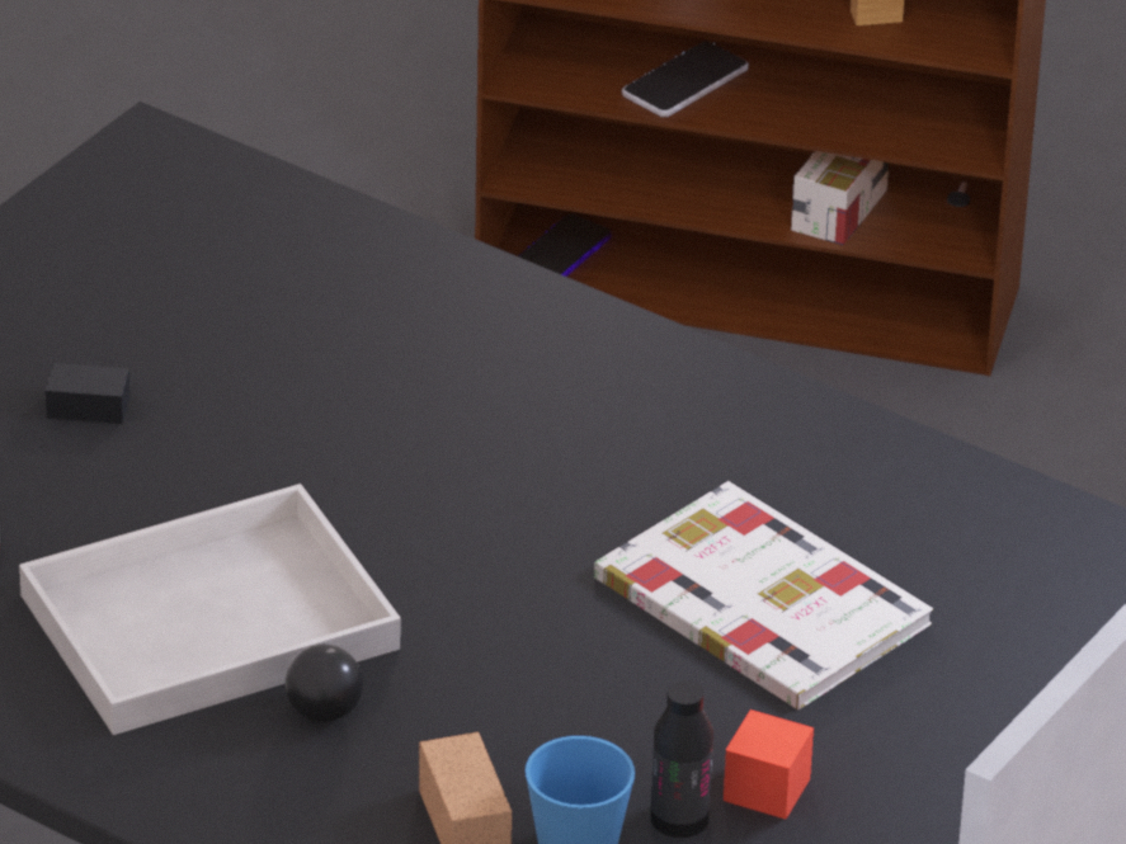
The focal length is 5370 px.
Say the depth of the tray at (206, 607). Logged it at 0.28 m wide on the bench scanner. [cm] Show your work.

True span = 28.0 cm, as given
Edge pixels: (58, 652), (358, 562)
Span in the image = sqrt((358 - 58)^2 + (652 - 562)^2) = 313 px
Depth = focal length * true span / span in the image = 5370 * 28.0 / 313 = 480.4 cm
